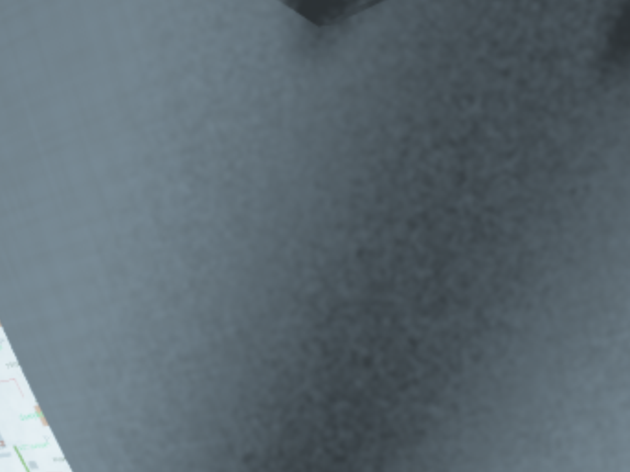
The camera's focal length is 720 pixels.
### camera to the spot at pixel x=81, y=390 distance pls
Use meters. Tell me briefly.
0.204 meters or so.

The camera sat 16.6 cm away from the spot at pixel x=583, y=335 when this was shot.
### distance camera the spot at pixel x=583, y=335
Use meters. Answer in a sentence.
The answer is 0.166 meters.

